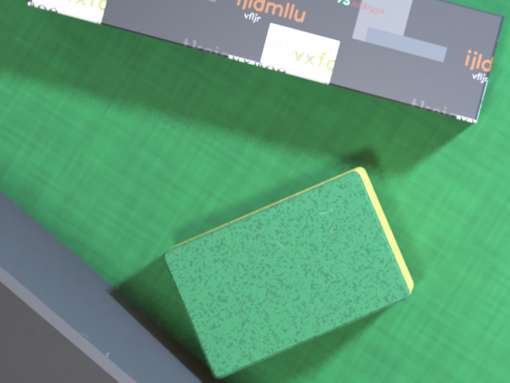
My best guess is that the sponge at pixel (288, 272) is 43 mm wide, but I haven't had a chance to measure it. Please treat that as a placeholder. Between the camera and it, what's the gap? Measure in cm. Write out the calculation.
True size ≈ 5.7 cm
Opposite edges: (261, 208), (316, 337)
Size in pixels = √((316 - 261)² + (337 - 208)²) = 140 px
Focal length ≈ 2480 px
Depth = focal length × true size / size in pixels = 2480 × 5.7 / 140 = 101.0 cm
